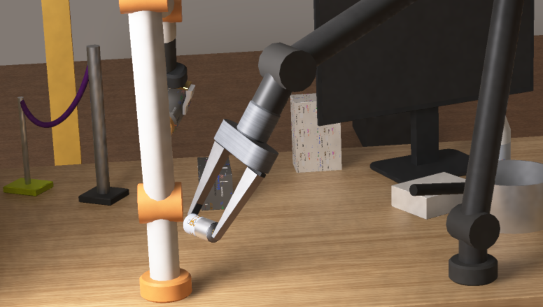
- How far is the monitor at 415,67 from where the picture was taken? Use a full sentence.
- The distance between the lens and the monitor at 415,67 is 3.22 m.
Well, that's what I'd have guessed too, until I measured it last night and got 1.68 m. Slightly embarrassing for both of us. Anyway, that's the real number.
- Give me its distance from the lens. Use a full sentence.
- The depth of the monitor at 415,67 is 1.68 m.
